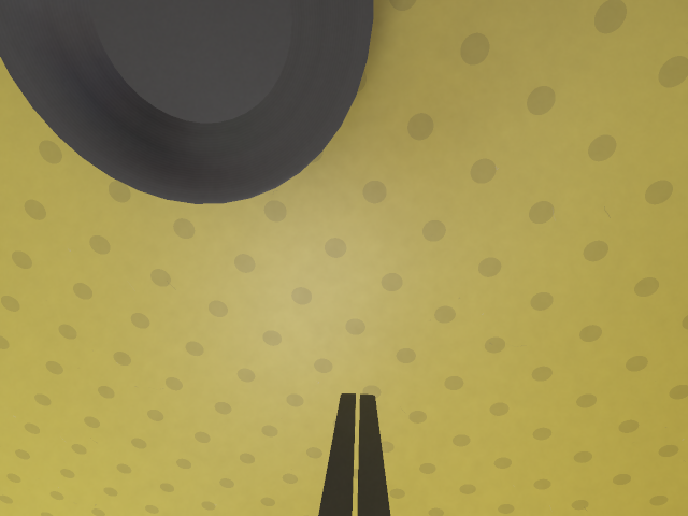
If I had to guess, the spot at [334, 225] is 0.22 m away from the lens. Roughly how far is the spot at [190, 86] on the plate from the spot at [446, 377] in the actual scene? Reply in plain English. approx 0.211 m
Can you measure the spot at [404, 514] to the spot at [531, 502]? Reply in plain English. I'd say 0.095 m.
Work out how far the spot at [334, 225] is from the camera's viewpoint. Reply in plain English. About 0.199 m from the camera.
